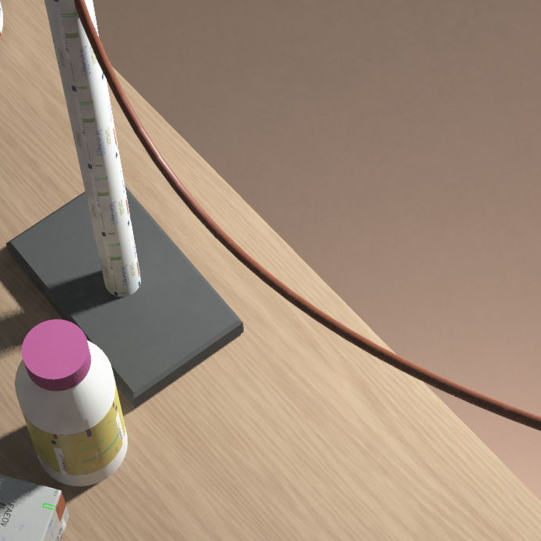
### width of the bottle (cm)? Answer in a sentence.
The width of the bottle is 4.5 cm.

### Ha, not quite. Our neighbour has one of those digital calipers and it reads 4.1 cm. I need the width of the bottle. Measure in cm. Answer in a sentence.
The true width of the bottle is 4.1 cm.

